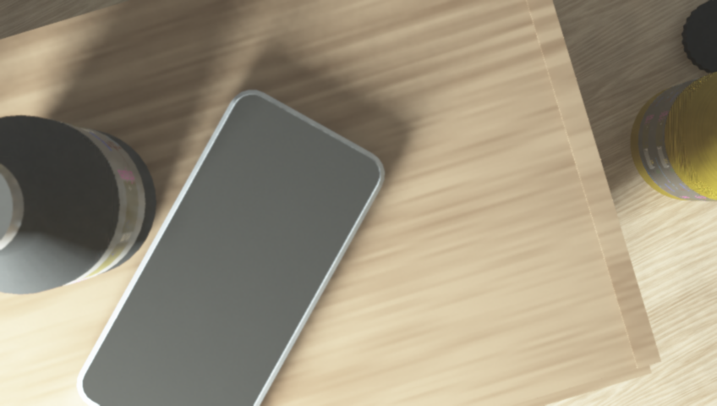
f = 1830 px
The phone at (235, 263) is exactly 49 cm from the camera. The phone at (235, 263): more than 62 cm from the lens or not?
nope
